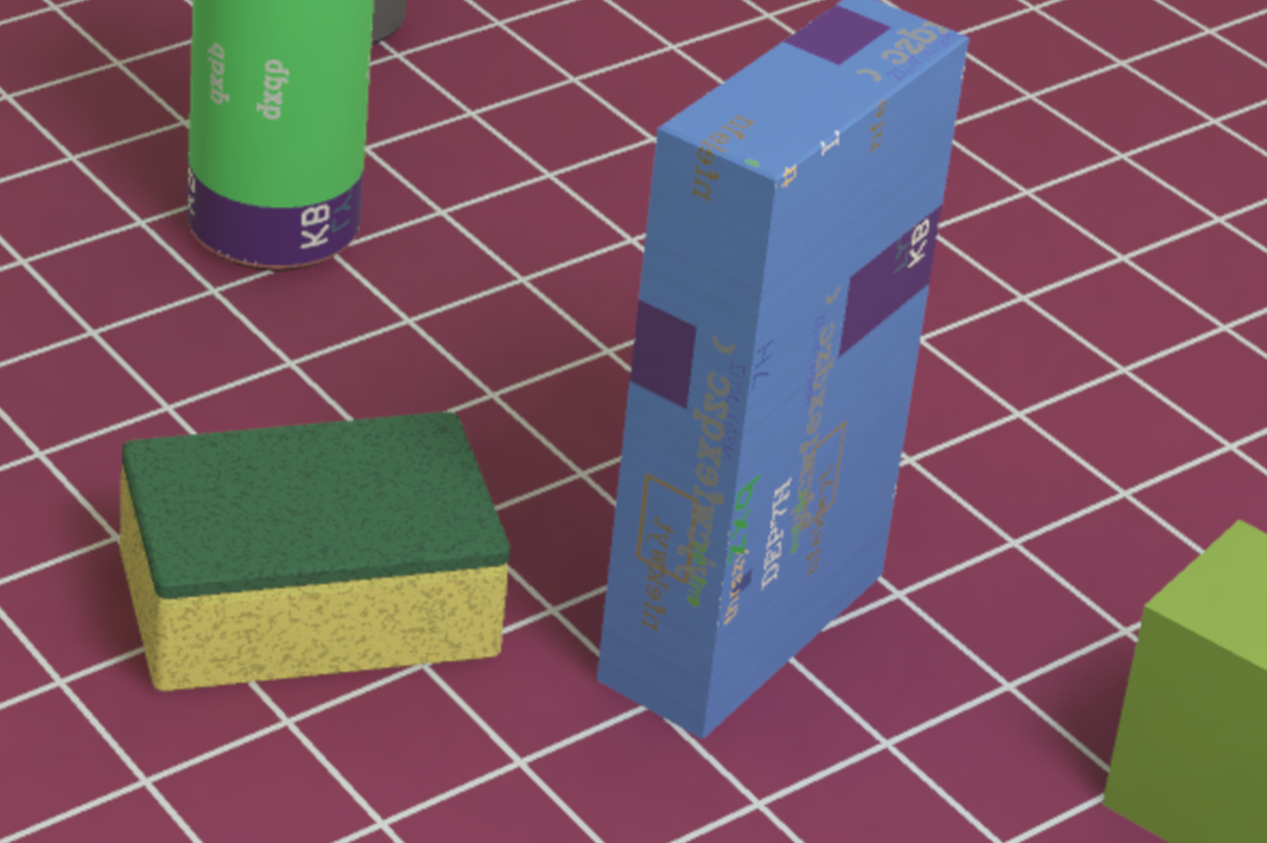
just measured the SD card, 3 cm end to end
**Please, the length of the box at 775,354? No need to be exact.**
About 18 cm.

